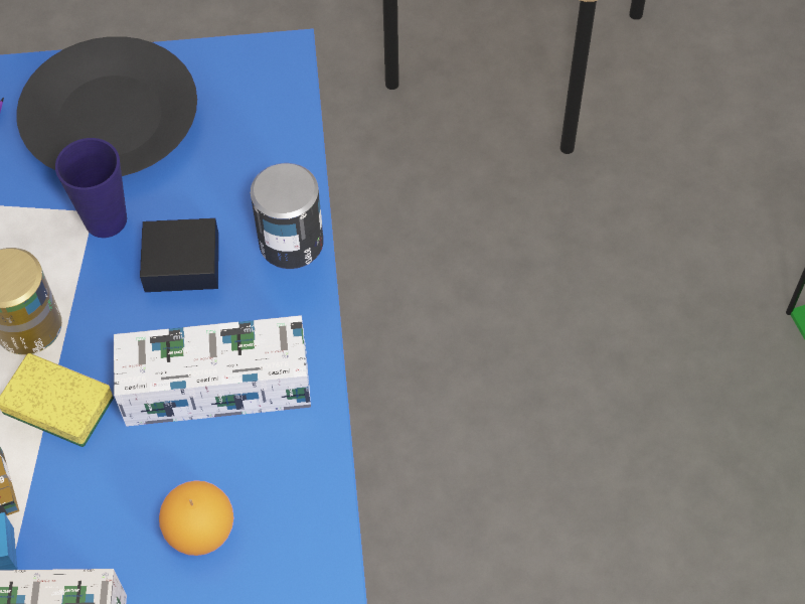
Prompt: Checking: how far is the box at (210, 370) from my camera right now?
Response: 1.52 m

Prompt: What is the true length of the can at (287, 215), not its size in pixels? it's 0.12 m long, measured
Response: 0.12 m

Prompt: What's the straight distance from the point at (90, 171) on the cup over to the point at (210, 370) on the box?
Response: 0.3 m

